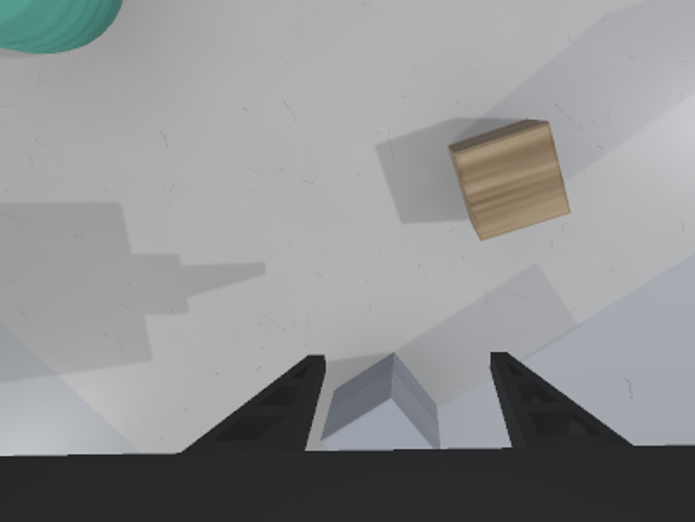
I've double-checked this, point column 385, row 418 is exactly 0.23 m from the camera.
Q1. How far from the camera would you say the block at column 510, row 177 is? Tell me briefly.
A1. 0.184 m from the camera.

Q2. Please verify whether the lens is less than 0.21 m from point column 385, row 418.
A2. No.

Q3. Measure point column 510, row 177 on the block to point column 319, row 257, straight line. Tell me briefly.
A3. I get 0.116 m.

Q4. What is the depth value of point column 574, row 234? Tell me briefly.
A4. The camera is 0.229 m from point column 574, row 234.

